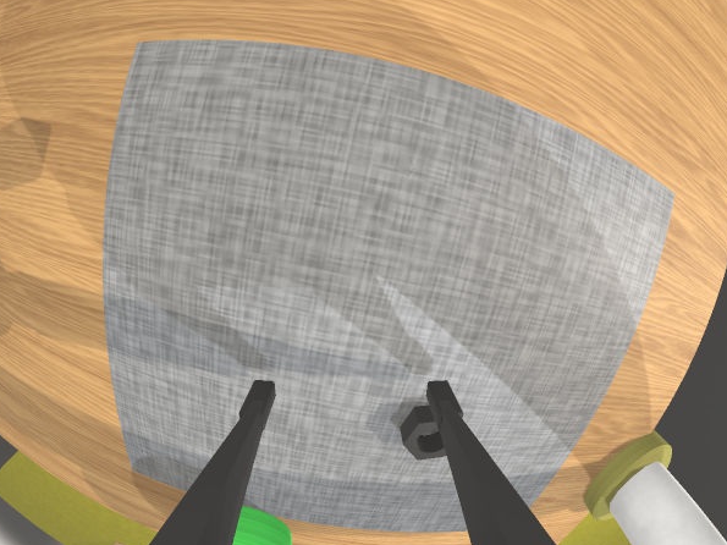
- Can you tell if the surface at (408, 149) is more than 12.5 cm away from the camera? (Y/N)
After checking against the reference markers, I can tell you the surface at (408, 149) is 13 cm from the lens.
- Y
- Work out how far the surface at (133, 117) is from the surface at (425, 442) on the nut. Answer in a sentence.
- I get 22.3 cm.
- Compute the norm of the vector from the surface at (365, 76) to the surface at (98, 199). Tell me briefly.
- Straight line: 14.3 cm.
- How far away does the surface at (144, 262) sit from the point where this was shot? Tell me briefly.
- 13.7 cm from the camera.
